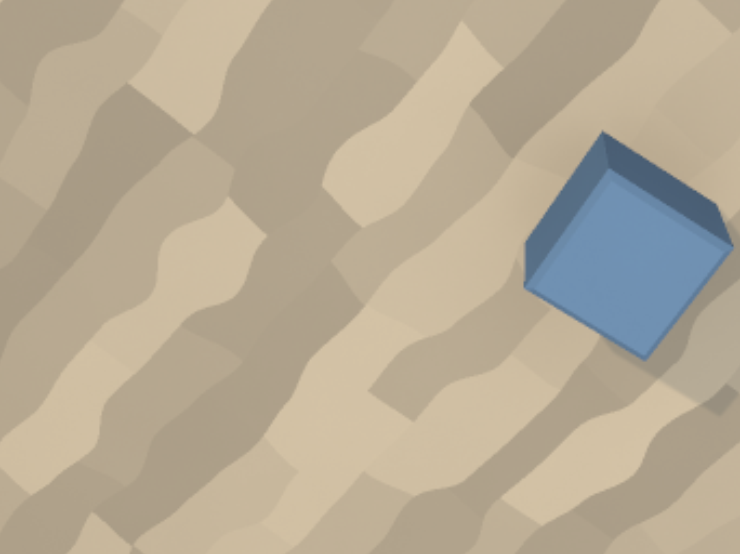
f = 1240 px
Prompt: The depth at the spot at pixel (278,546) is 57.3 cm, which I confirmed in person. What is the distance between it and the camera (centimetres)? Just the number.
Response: 57.3

